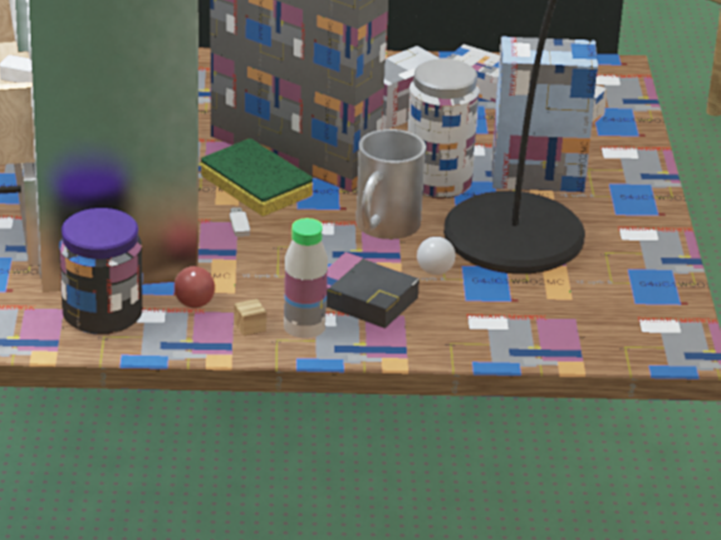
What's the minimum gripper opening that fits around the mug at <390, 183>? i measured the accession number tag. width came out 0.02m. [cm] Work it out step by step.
Depth ≈ 243.9 cm
Endpoints: (358, 182), (422, 186)
Apparent size = √((422 − 358)² + (186 − 182)²) = 64 px
Focal length ≈ 2280 px
Actual size = depth × apparent size ÷ focal length = 243.9 × 64 ÷ 2280 = 6.8 cm
